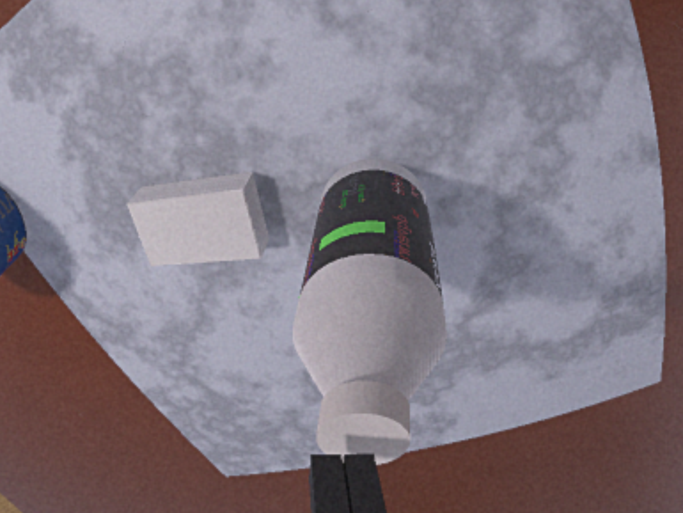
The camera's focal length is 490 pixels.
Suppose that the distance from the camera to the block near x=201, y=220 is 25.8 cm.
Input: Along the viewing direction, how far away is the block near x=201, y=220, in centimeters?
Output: 25.8
